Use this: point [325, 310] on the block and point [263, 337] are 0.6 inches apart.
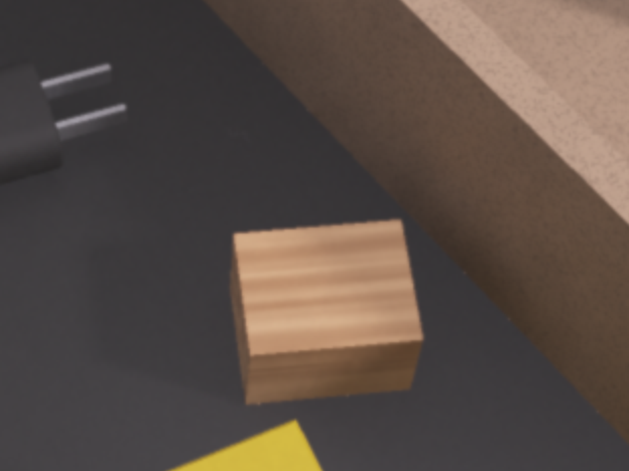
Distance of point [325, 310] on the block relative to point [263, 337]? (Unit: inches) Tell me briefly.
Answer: You said it's 0.6 inches.
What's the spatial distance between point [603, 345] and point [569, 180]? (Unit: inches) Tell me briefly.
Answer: 1.8 inches
